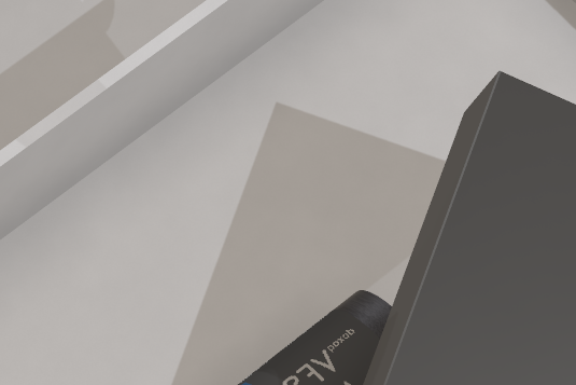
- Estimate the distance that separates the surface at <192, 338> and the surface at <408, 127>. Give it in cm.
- 15 centimetres.
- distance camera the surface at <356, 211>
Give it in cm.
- 131 centimetres.
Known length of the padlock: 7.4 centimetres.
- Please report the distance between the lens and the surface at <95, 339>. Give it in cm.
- 127 centimetres.
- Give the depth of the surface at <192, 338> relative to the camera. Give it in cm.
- 128 centimetres.
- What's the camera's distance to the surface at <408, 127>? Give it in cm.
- 133 centimetres.
